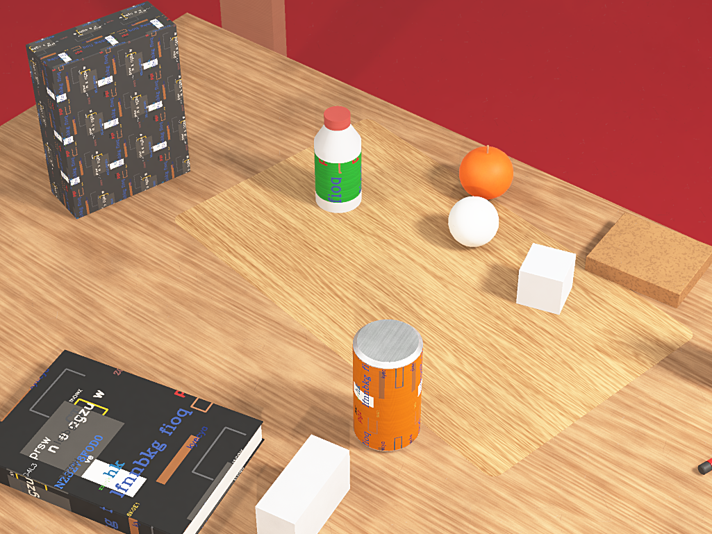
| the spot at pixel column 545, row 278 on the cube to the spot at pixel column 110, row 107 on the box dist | 0.52 meters. |
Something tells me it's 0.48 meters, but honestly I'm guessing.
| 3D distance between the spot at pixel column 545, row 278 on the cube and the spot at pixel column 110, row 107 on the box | 0.52 meters. |
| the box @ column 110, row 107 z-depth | 1.66 meters. |
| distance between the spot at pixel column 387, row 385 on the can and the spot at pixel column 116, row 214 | 0.49 meters. |
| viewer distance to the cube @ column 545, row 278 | 1.57 meters. |
